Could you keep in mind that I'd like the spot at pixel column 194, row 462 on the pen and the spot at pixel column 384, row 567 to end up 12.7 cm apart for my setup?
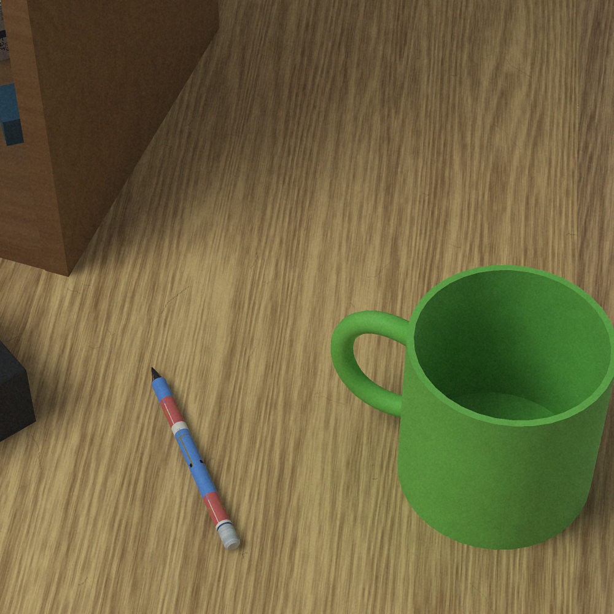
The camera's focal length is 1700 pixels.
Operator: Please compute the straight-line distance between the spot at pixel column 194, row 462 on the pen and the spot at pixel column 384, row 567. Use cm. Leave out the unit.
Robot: 9.7
